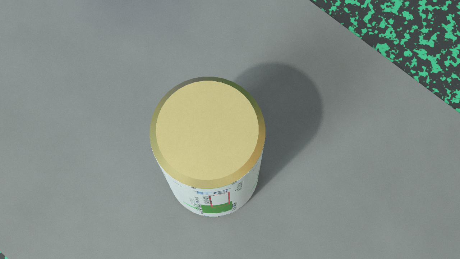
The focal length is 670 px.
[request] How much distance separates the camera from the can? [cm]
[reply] 37.3cm
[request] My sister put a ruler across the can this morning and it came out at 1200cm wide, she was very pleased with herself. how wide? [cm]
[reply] It looks closer to 6.4cm, so I'd double-check that 1200cm.
